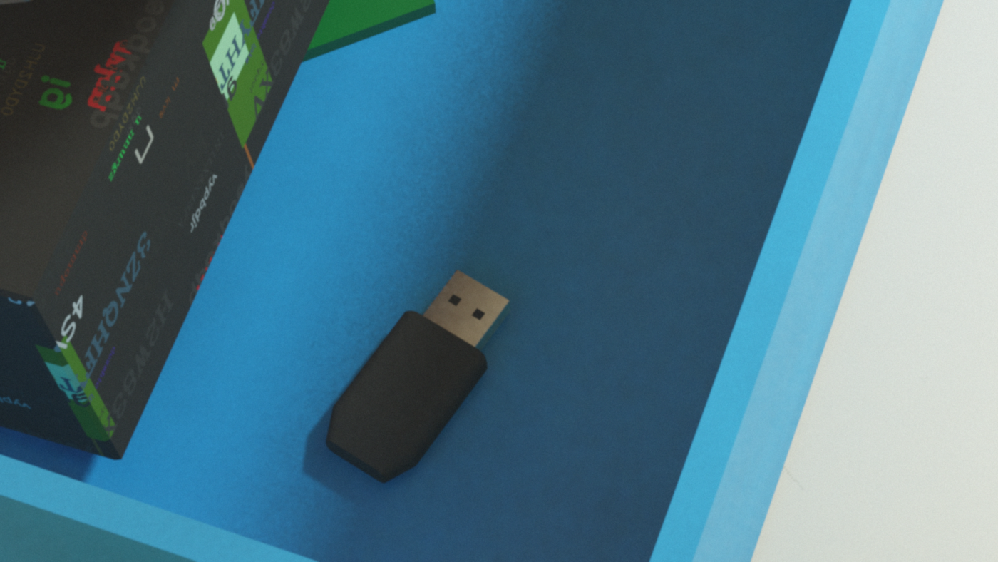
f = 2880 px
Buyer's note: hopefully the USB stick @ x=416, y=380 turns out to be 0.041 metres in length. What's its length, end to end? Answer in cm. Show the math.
Depth ≈ 52.6 cm
Edges: (353, 465), (485, 286)
Apparent size = √((485 - 353)² + (465 - 286)²) = 222 px
Physical size = depth · apparent size / focal length = 52.6 · 222 / 2880 = 4.1 cm
